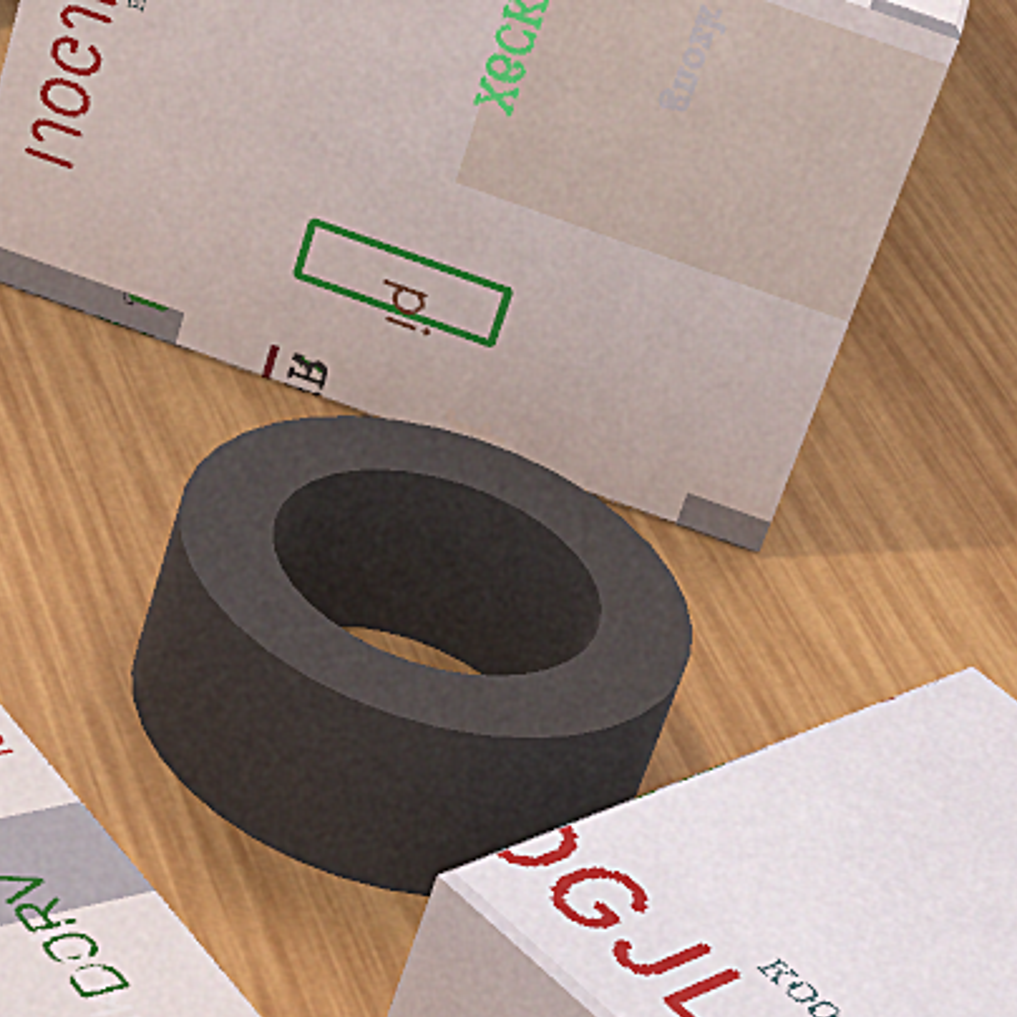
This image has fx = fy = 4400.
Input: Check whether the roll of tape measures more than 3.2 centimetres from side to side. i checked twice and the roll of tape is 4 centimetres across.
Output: yep
